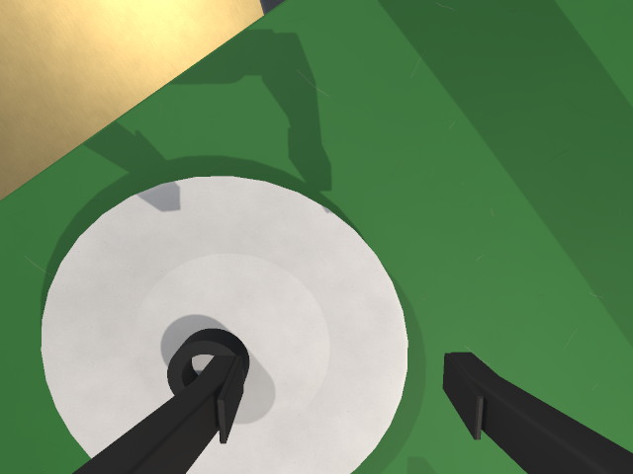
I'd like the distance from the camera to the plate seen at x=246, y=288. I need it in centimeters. approximately 23.1 centimeters
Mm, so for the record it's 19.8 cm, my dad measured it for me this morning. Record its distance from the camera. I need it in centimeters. 19.8 centimeters
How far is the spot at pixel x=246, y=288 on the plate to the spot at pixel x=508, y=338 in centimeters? approximately 16.6 centimeters
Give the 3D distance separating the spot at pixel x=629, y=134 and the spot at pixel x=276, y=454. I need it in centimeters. approximately 28.4 centimeters
